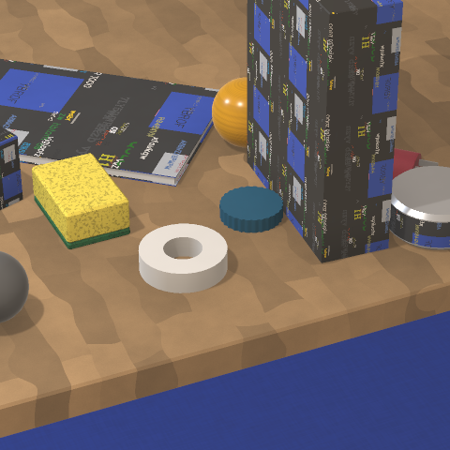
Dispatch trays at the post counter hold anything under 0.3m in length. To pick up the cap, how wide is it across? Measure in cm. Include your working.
Distance from the camera ~ 137.8 cm
Opposite edges: (219, 209), (282, 209)
Size in pixels = 282 - 219 = 63 px
Focal length ~ 1630 px
True size = distance from the camera * size in pixels / focal length = 137.8 * 63 / 1630 = 5.3 cm
